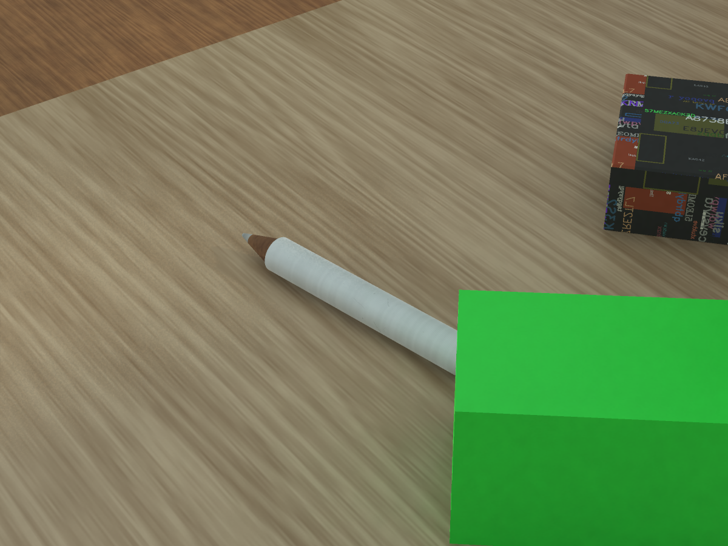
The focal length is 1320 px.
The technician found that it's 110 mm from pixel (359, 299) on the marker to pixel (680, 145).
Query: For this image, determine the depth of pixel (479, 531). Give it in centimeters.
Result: ~29.7 cm.
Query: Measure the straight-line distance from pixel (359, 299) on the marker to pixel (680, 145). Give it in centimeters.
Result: 11 cm.
